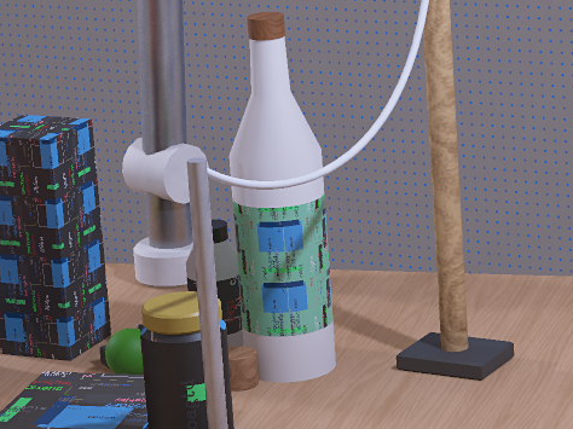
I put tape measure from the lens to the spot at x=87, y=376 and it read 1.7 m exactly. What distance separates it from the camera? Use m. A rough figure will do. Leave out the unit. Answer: 1.7
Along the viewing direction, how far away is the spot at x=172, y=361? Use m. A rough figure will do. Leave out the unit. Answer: 1.5
